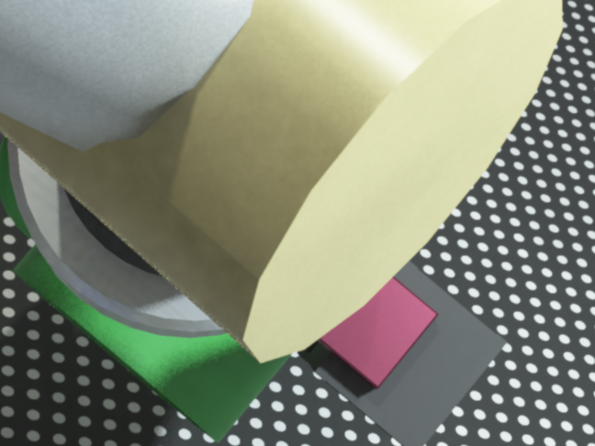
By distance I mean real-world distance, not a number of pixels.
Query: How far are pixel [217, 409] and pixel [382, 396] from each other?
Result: 9.9 cm
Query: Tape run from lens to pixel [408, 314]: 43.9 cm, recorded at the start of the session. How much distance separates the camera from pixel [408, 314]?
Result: 43.9 cm
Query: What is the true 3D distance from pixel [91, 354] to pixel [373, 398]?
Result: 19.9 cm
